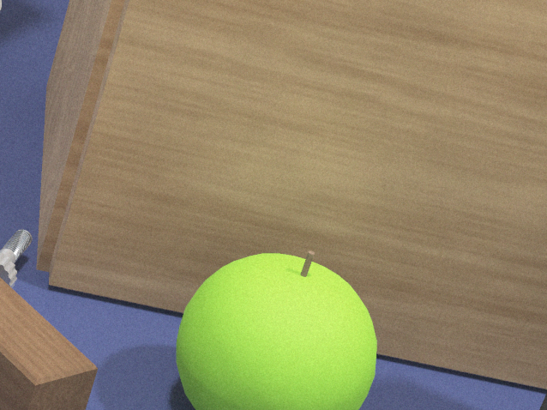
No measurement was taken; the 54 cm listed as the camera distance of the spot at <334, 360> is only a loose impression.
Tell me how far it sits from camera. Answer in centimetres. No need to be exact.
75 cm
